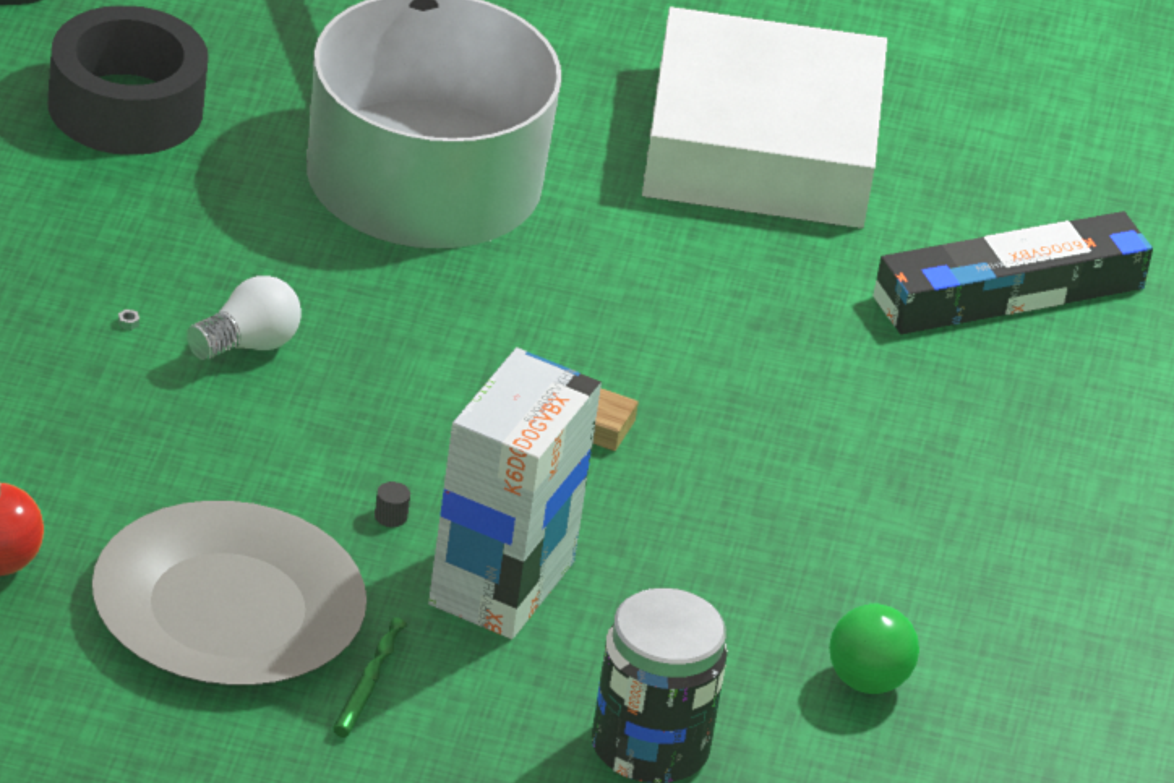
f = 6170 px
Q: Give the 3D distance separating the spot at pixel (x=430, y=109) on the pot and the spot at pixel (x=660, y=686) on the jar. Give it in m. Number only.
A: 0.69
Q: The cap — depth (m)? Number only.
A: 3.99
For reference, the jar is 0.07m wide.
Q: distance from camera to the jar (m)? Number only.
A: 3.59
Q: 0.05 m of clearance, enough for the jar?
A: No.
